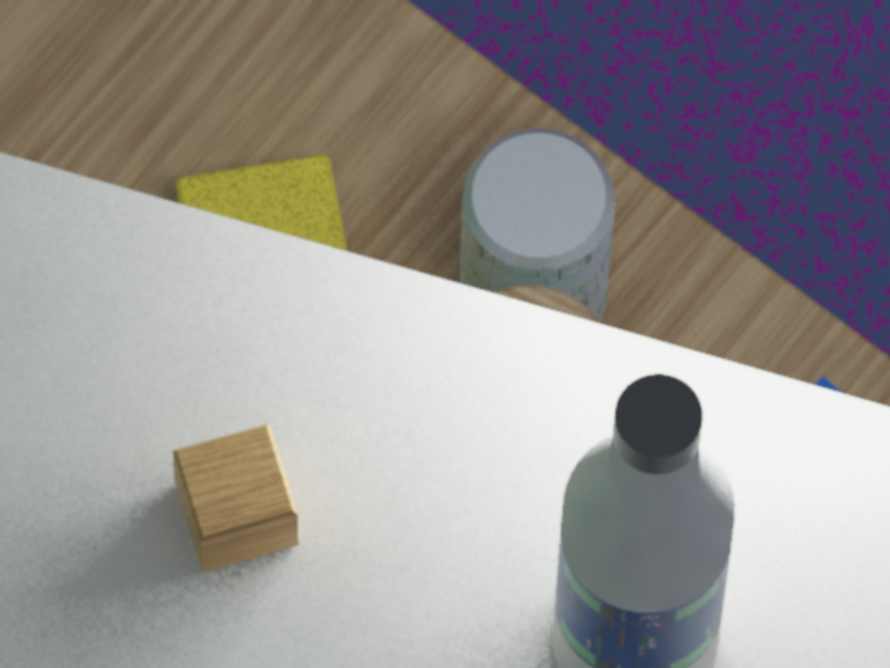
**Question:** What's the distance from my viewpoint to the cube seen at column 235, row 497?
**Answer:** The depth is 2.92 meters.

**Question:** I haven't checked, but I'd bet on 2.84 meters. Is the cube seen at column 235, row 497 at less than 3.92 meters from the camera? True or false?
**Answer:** true

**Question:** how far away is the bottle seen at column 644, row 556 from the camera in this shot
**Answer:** Depth: 2.78 meters.

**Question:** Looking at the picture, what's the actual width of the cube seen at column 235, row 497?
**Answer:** It's about 0.04 meters across.

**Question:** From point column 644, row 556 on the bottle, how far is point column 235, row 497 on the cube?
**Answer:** It's about 0.2 meters.

